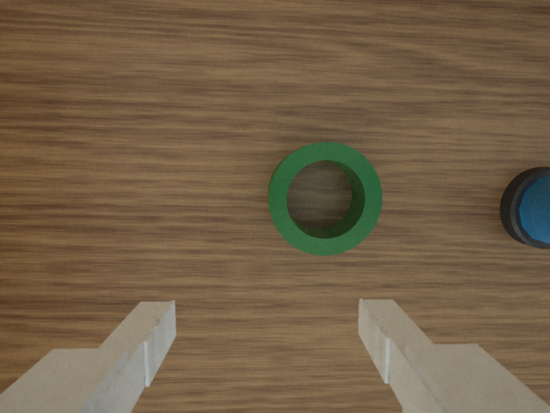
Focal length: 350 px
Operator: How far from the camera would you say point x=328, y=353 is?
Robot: Roughly 407mm
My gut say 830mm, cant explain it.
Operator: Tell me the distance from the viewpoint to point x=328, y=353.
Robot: Roughly 407mm
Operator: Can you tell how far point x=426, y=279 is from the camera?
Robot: Roughly 401mm
